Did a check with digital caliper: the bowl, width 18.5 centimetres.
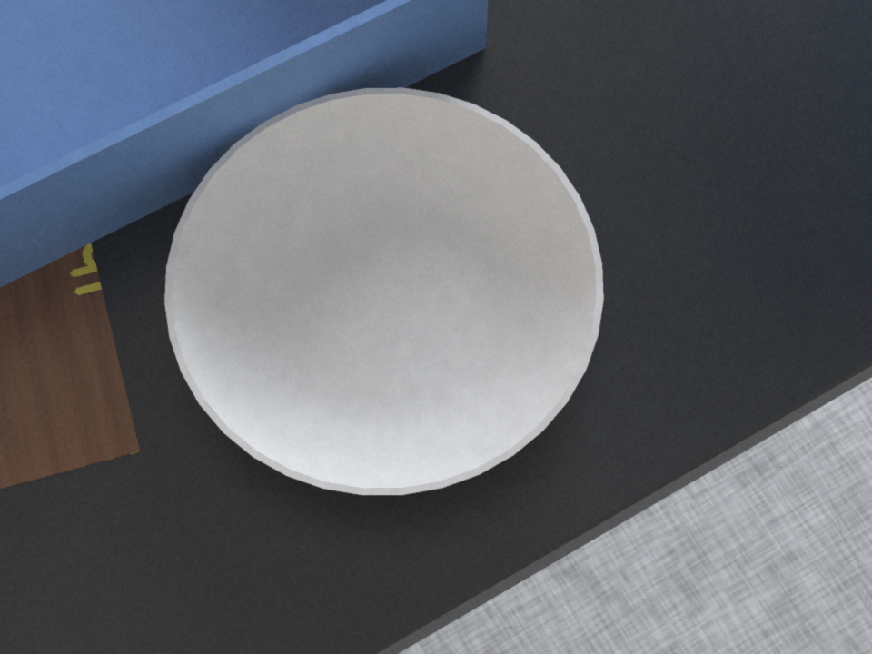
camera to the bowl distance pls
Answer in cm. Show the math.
Actual size = 18.5 cm (given)
Edges: (165, 291), (602, 291)
Apparent size = 602 - 165 = 437 px
Focal length ≈ 1880 px
Depth = focal length × actual size / apparent size = 1880 × 18.5 / 437 = 79.6 cm
